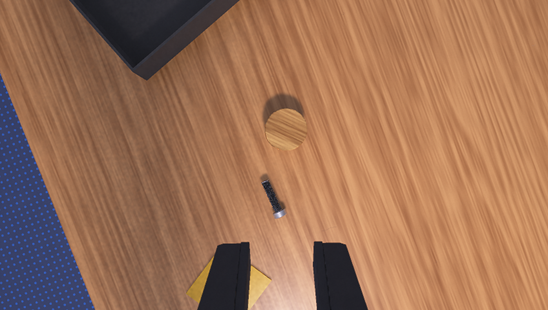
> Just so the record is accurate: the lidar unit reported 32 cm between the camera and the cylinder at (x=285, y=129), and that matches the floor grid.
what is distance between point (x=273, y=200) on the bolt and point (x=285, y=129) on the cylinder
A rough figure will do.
Approx. 5 cm
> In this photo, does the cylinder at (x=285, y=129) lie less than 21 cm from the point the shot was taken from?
No
